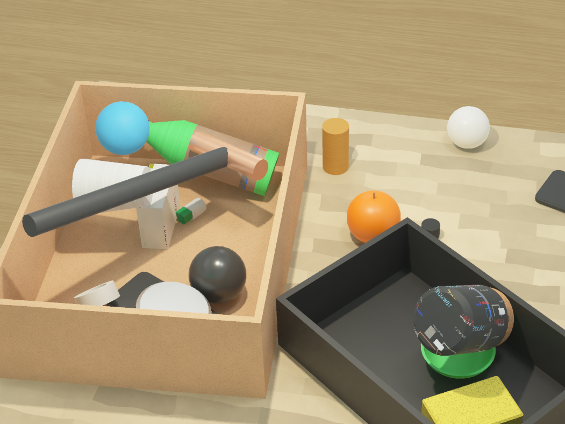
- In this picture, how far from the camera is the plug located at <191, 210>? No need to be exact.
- approx. 5 feet
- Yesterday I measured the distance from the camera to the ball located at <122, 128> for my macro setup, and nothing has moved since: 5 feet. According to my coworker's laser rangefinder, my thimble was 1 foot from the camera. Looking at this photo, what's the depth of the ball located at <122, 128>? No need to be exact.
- 5 feet
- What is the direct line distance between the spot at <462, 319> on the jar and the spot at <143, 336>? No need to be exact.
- approx. 1 foot
